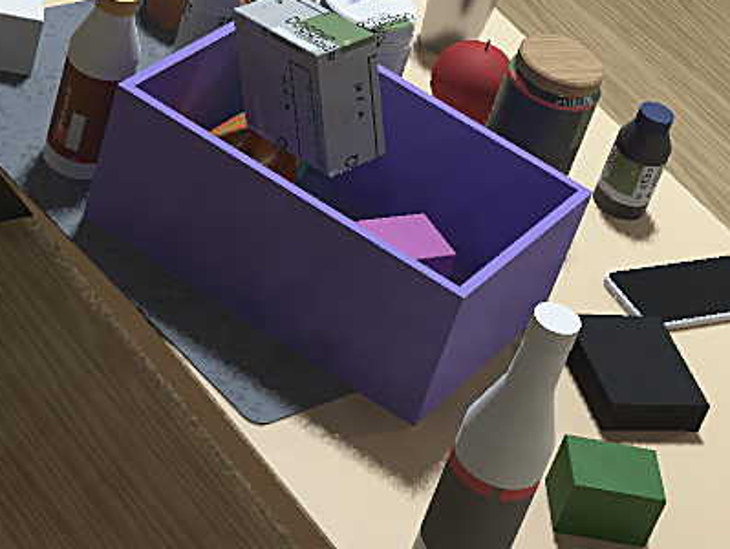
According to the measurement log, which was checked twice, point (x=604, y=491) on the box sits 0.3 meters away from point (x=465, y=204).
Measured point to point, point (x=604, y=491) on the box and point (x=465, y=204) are 0.3 meters apart.
